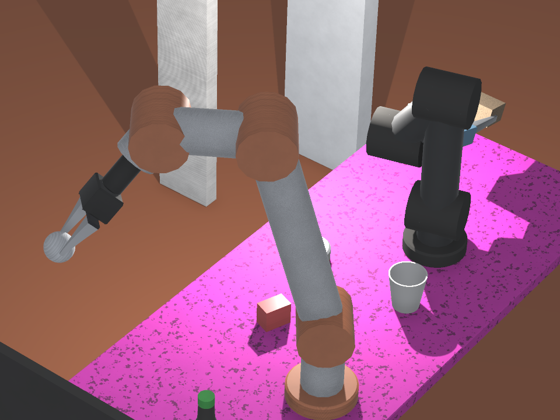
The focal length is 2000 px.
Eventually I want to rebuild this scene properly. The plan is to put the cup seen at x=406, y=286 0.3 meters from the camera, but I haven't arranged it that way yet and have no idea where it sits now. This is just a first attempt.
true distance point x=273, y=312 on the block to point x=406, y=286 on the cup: 0.3 meters
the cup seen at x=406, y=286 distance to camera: 4 meters
